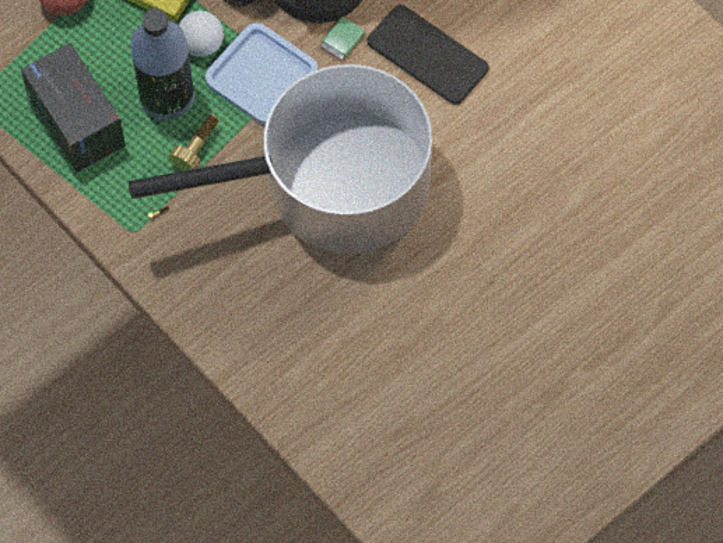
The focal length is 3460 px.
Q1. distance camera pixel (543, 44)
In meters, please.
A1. About 4.29 meters

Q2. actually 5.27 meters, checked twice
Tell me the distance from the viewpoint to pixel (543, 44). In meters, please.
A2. 5.27 meters

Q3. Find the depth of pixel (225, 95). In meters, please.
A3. About 5.23 meters

